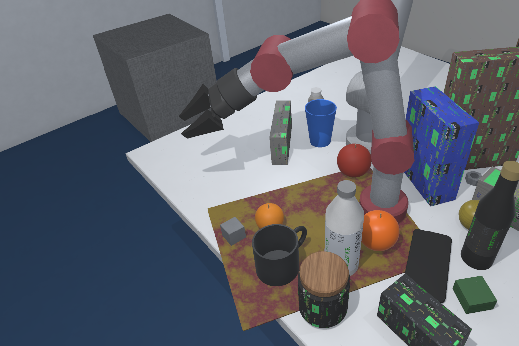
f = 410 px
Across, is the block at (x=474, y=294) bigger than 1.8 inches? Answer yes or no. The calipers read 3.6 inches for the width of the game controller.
Yes
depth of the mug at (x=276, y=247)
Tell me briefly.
About 31.9 inches.
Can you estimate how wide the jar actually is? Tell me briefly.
Probably around 3.2 inches.
